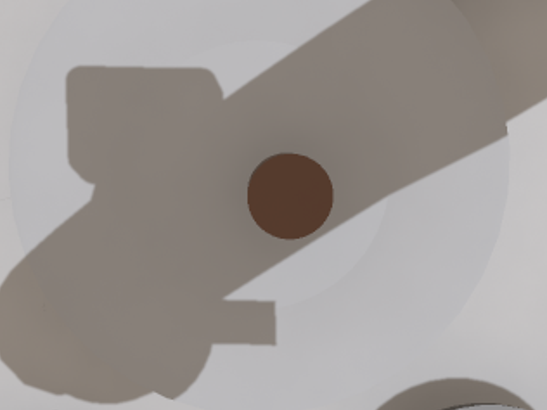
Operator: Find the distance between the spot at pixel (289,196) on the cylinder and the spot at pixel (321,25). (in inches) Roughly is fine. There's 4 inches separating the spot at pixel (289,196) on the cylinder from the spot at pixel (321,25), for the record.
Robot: 4
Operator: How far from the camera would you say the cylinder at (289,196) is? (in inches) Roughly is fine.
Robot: 12
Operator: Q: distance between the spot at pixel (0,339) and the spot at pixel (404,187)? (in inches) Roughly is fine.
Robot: 11
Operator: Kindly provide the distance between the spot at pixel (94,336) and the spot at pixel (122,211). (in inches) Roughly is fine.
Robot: 3
